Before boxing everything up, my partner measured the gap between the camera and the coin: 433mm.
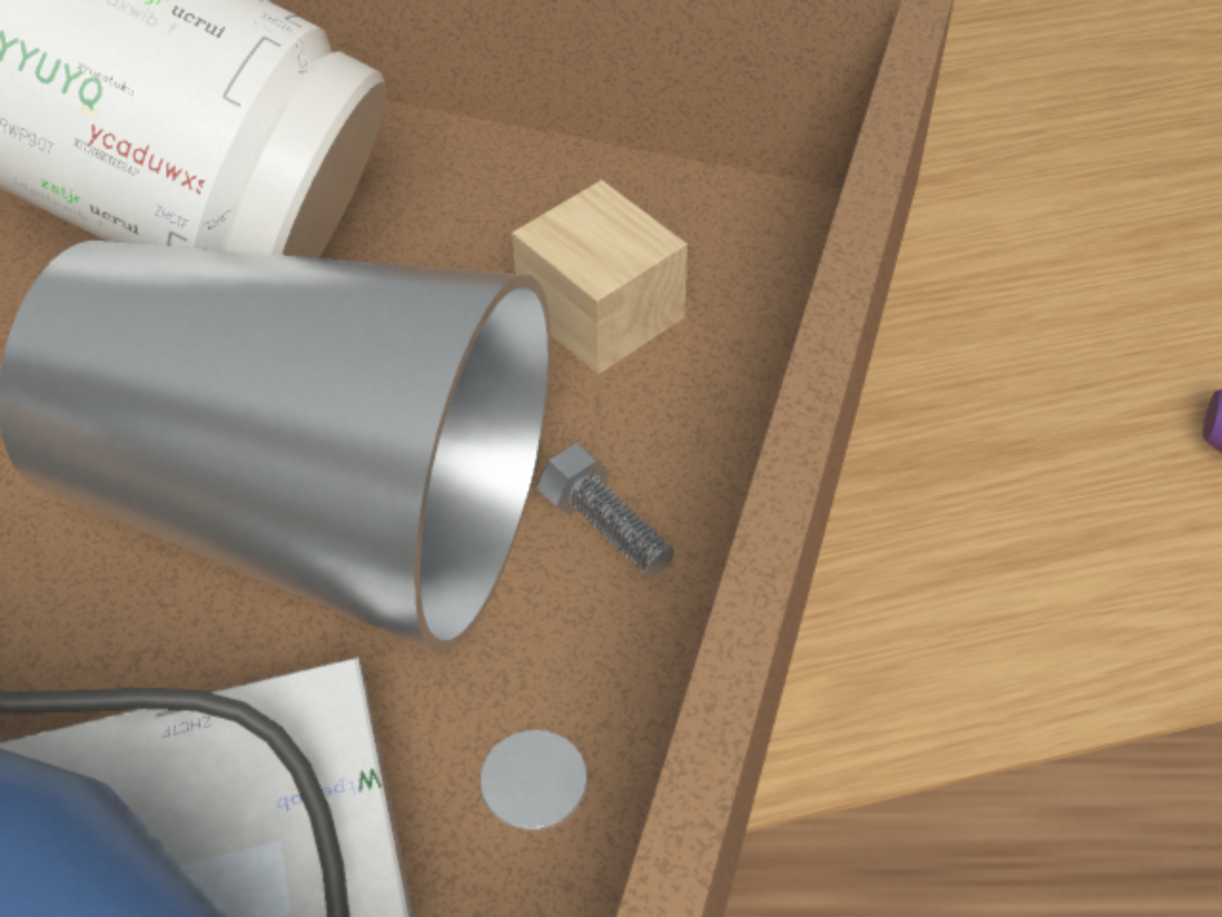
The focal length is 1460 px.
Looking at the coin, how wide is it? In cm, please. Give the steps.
Depth = 43.3 cm (from the question)
Endpoints: (480, 780), (587, 780)
Size in the image = 587 - 480 = 107 px
Real size = depth * size in the image / focal length = 43.3 * 107 / 1460 = 3.2 cm
